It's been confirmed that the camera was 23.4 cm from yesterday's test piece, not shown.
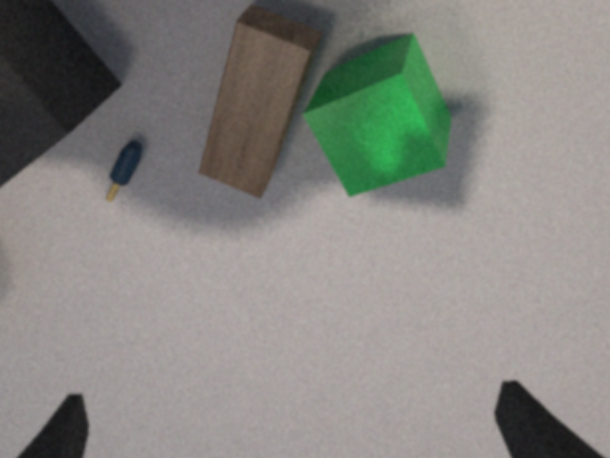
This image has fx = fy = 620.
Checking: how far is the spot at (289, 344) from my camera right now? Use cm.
About 36.7 cm.
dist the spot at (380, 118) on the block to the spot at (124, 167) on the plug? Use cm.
They're about 14 cm apart.
